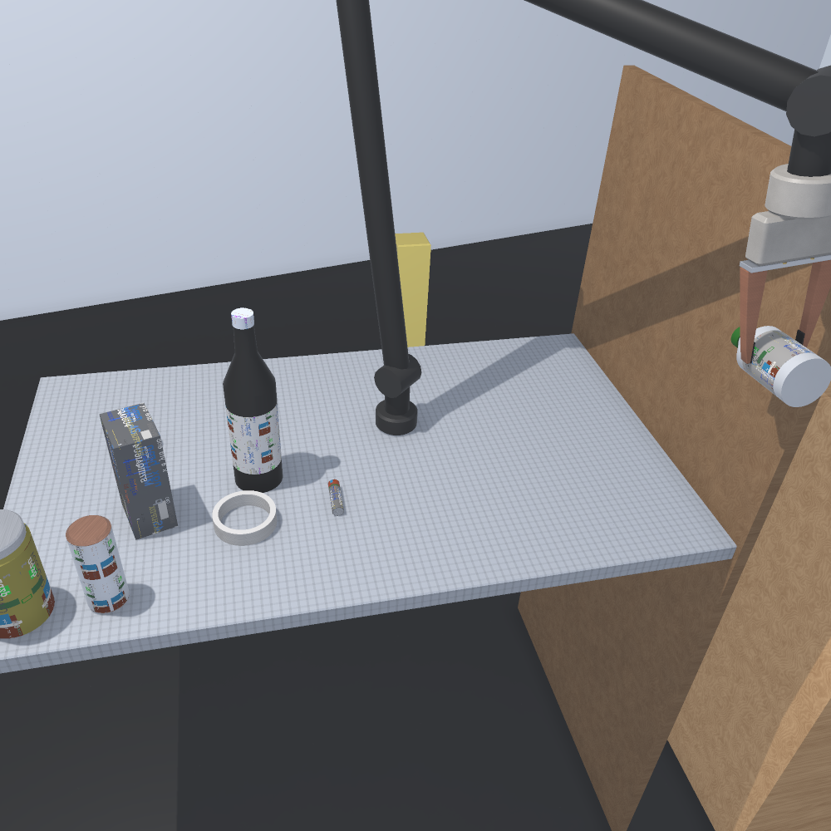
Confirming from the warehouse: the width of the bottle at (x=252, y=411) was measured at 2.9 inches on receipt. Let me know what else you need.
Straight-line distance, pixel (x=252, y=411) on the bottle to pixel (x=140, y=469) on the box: 6.8 inches.
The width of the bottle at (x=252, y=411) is 2.9 inches.
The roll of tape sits 43.1 inches from the camera.
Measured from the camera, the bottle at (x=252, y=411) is 43.3 inches away.
